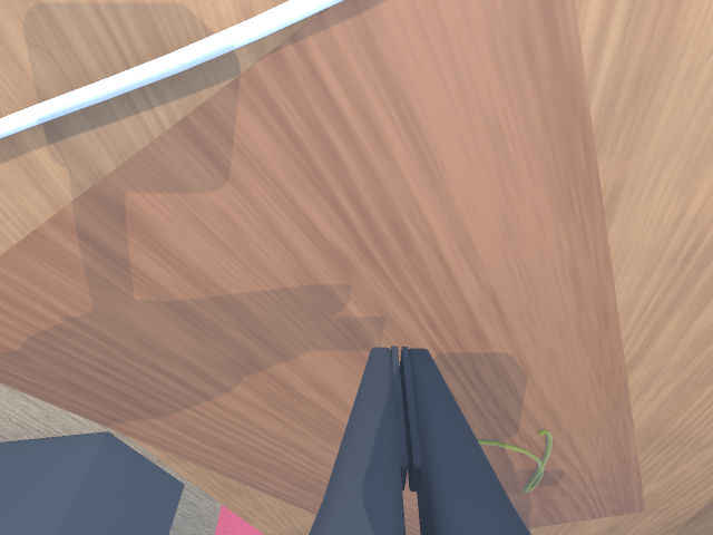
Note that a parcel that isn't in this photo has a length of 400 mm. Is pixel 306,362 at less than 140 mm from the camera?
no
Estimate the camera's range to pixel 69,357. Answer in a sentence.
Its depth is about 177 mm.
